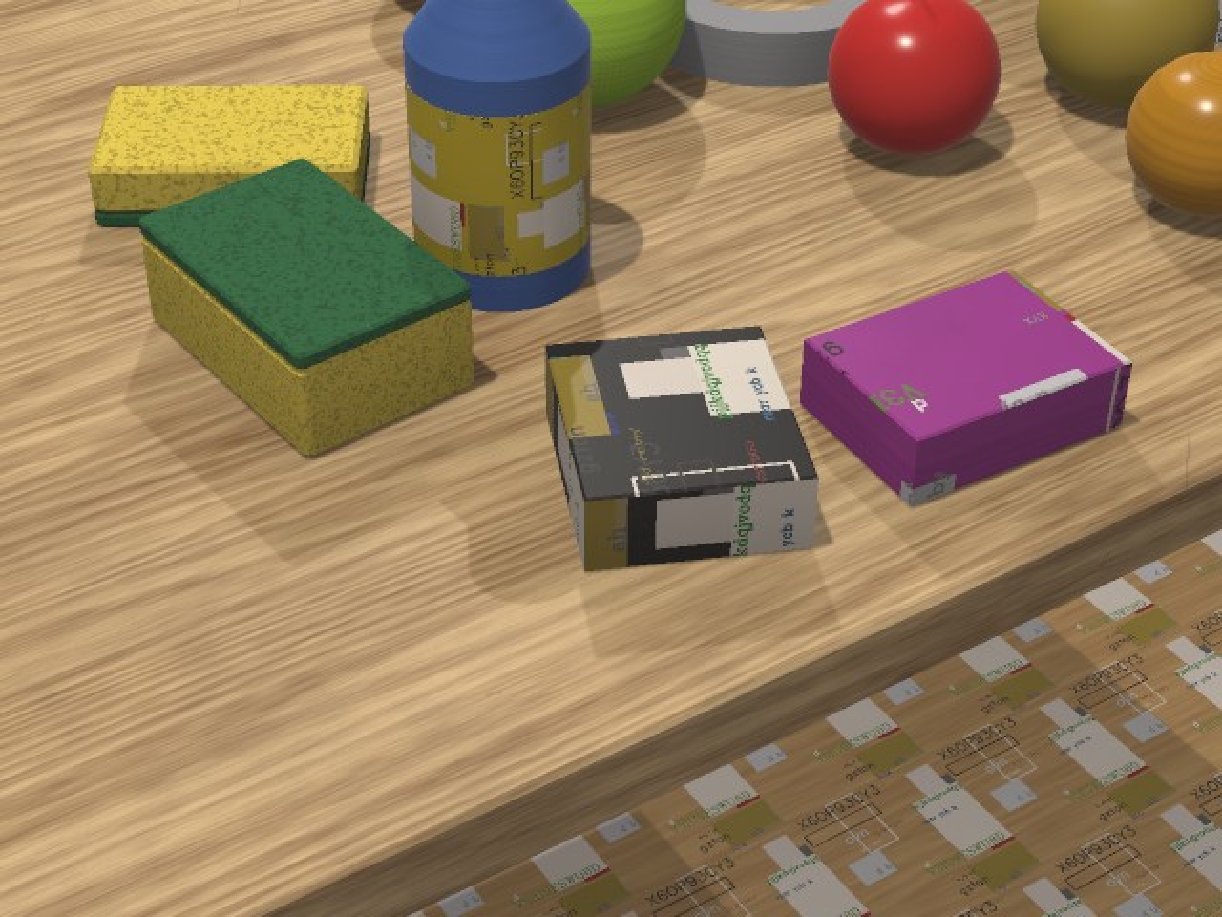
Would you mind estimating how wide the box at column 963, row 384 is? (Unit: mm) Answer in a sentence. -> The box at column 963, row 384 has a width of 91 mm.
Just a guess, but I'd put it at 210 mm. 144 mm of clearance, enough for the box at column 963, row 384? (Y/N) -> Y
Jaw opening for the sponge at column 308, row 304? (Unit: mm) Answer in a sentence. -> The sponge at column 308, row 304 has a width of 75 mm.
